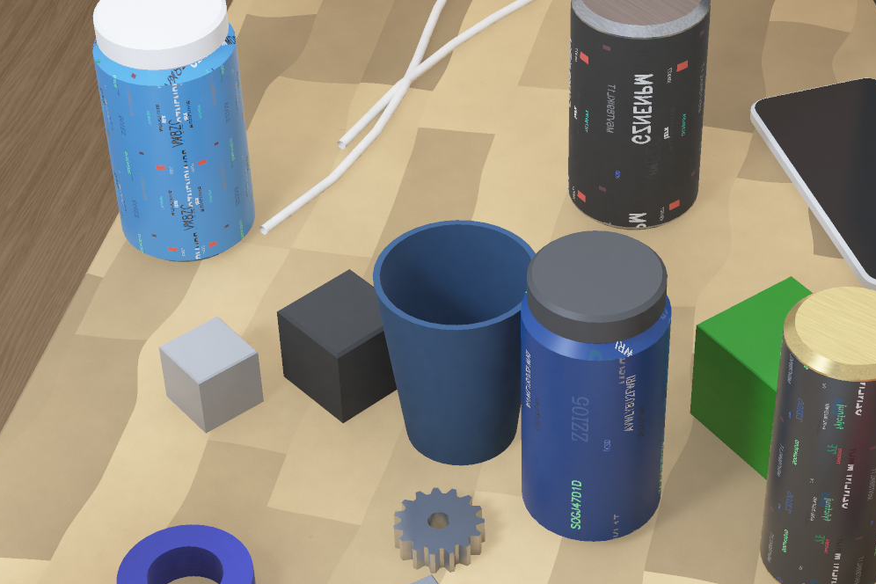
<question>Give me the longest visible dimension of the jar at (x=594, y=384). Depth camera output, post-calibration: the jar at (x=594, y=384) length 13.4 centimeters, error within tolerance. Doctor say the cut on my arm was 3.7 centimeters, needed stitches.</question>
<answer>13.4 centimeters.</answer>
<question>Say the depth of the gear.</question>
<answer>Around 91 centimeters.</answer>
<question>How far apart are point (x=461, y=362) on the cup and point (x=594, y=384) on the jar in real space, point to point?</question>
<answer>Around 7.3 centimeters.</answer>
